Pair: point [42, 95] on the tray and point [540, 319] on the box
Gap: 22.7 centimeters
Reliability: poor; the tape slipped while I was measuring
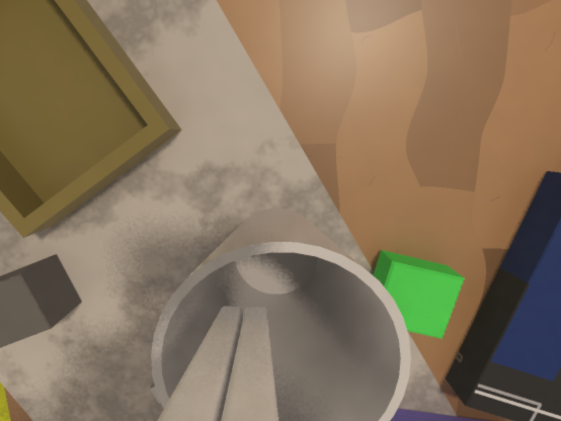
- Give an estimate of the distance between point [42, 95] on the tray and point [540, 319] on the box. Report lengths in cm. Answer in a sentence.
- The segment joining point [42, 95] on the tray and point [540, 319] on the box has a length of 28.9 centimeters.
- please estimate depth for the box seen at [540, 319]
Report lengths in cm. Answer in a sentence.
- Seen from the camera, the box seen at [540, 319] lies at a depth of 20.1 centimeters.
